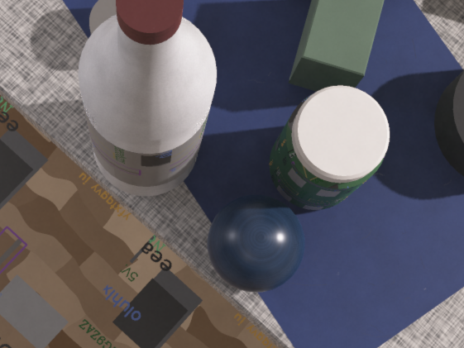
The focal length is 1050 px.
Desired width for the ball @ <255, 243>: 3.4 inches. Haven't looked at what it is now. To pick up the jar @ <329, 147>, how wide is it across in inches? 2.5
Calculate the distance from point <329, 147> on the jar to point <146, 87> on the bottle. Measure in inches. 6.3
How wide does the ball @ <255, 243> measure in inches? 2.5
